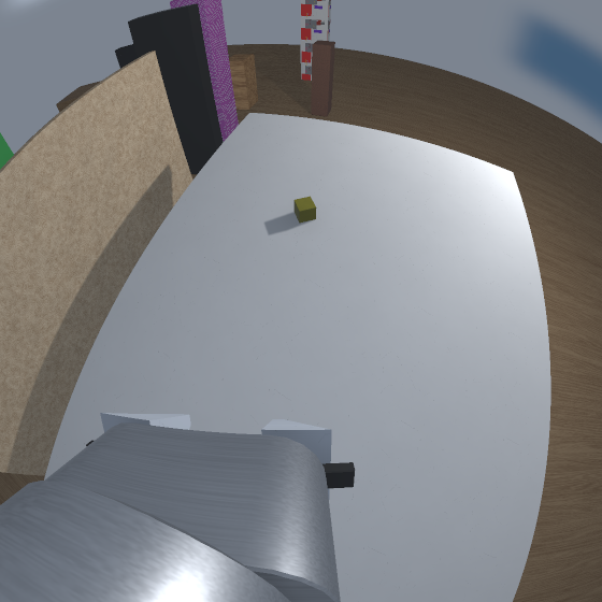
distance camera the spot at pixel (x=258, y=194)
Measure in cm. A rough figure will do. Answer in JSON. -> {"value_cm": 52}
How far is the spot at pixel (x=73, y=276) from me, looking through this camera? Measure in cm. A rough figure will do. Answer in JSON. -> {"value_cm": 58}
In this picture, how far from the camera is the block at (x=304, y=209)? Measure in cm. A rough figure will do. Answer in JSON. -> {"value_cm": 46}
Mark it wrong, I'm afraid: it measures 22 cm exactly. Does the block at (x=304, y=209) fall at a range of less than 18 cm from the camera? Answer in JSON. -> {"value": false}
